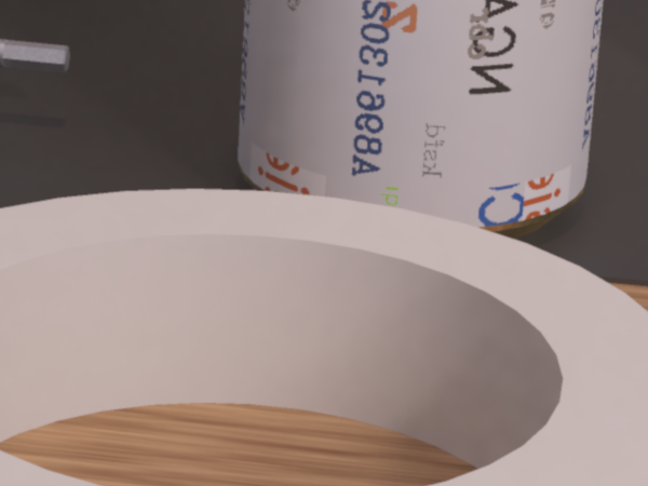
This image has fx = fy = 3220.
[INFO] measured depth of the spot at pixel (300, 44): 0.464 m
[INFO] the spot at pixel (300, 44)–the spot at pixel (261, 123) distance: 0.017 m
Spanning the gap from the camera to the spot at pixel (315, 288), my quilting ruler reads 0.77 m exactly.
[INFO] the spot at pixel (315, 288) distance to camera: 0.77 m
